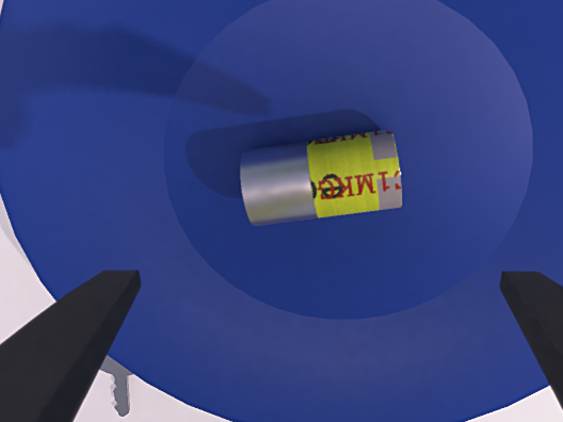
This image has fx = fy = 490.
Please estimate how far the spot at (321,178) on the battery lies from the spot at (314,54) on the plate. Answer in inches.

1.6 inches.

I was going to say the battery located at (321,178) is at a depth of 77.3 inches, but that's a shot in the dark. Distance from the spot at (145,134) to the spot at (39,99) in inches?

1.3 inches.

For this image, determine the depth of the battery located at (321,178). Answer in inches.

6 inches.

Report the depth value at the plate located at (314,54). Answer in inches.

6.2 inches.

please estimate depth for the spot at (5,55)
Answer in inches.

5.7 inches.

